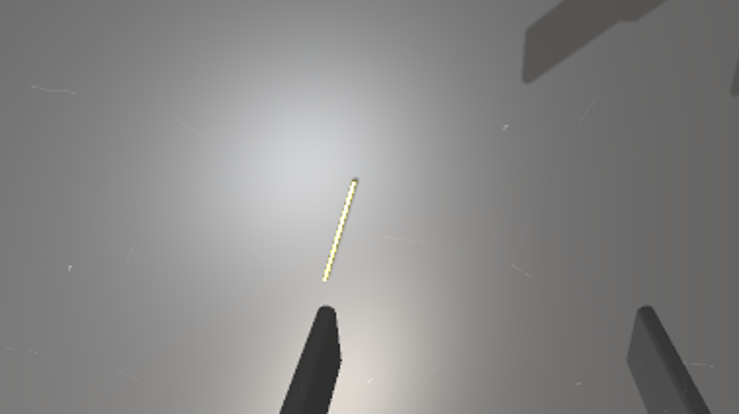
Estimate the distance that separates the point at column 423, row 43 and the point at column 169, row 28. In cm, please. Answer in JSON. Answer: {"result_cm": 12}
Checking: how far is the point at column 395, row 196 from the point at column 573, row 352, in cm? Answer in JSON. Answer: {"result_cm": 14.6}
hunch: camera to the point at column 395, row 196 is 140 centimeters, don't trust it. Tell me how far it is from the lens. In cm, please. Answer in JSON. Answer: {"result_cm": 26.5}
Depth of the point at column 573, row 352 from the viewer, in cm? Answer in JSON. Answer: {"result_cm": 28.6}
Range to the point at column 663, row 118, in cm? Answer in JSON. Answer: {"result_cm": 21.3}
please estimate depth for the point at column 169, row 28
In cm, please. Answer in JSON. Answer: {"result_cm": 25.1}
